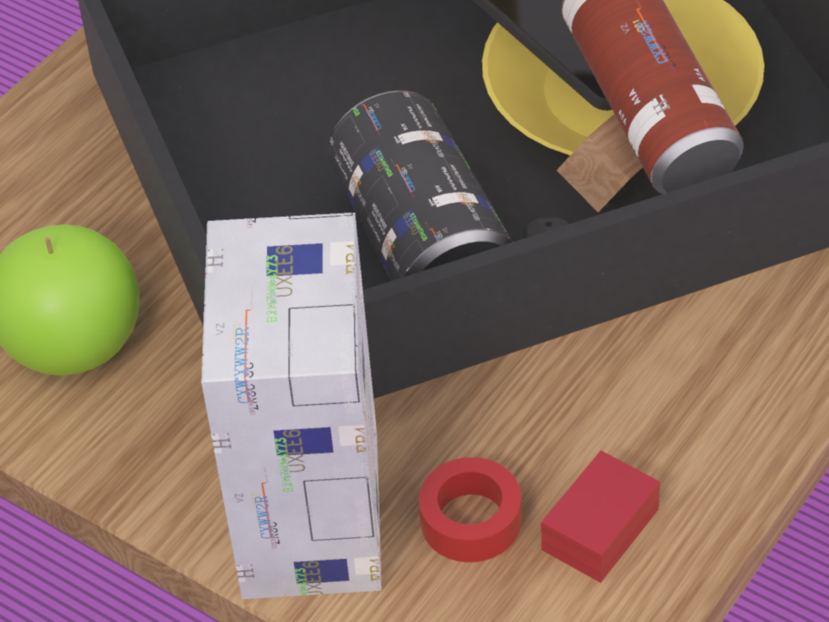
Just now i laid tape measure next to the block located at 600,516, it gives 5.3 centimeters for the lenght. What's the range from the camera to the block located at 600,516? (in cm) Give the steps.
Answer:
Physical size = 5.3 cm (your figure)
Edges: (563, 561), (636, 469)
Size in pixels = sqrt((636 - 563)^2 + (561 - 469)^2) = 117 px
Focal length: about 2280 px
Distance = focal length * physical size / size in pixels = 2280 * 5.3 / 117 = 103.3 cm
